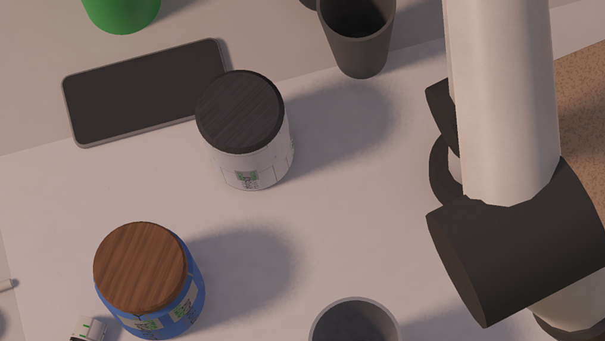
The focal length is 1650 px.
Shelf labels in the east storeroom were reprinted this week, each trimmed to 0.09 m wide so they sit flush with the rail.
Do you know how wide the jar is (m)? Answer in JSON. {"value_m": 0.08}
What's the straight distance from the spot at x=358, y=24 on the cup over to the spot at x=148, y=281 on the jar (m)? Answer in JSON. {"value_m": 0.32}
